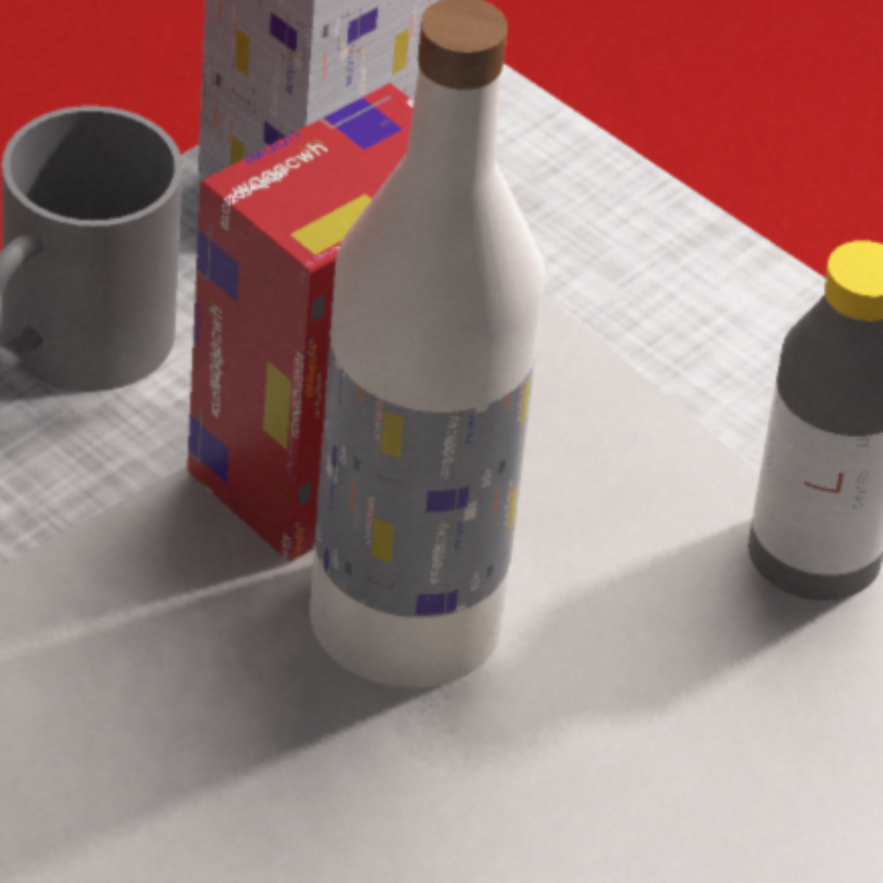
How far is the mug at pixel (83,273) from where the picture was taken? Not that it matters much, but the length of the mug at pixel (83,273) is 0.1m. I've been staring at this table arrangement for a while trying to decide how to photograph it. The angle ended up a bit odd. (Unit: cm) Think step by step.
Actual size = 10.0 cm (from the question)
Edge pixels: (59, 387), (117, 110)
Size in the image = sqrt((117 - 59)^2 + (387 - 110)^2) = 283 px
Focal length: about 4240 px
Distance from the camera = focal length * actual size / size in the image = 4240 * 10.0 / 283 = 149.8 cm
